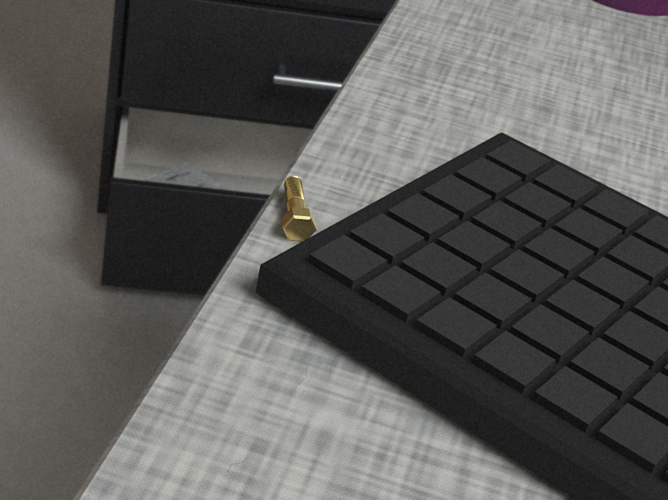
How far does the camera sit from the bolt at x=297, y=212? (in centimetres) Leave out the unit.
39
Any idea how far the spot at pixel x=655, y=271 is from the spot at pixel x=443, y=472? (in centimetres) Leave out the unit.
10.7
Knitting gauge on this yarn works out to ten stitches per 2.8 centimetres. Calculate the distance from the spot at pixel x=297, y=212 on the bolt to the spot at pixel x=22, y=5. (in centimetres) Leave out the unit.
178.5
